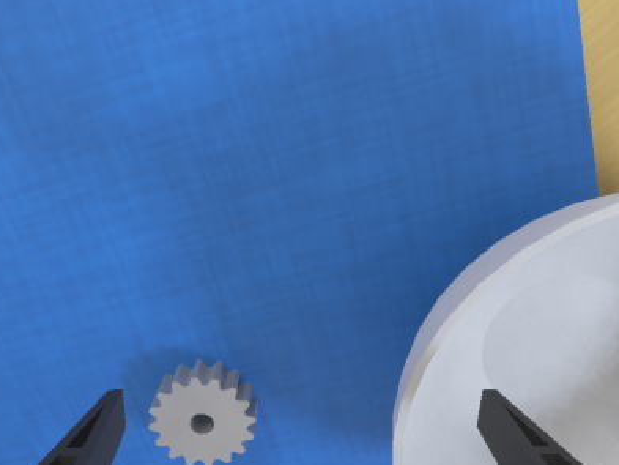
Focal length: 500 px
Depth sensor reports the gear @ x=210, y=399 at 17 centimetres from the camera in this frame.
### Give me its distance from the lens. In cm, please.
17 centimetres.

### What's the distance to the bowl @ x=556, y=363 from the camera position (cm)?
18 centimetres.

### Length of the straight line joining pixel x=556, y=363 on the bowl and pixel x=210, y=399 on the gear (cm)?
12 centimetres.

